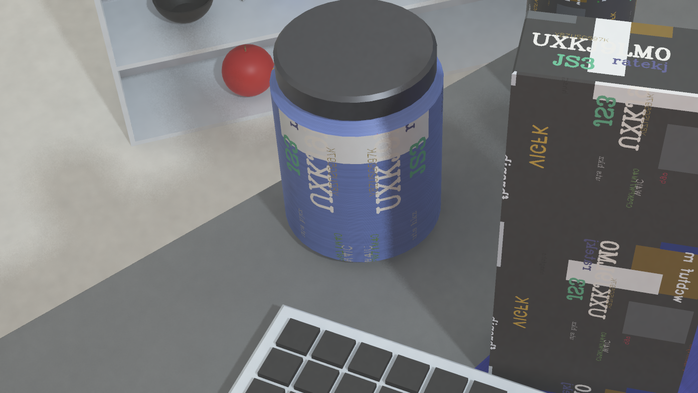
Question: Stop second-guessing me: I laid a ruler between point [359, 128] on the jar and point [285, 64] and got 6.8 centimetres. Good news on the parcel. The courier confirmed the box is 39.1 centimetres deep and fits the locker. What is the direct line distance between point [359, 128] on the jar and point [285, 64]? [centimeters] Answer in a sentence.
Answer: I get 6.8 centimetres.

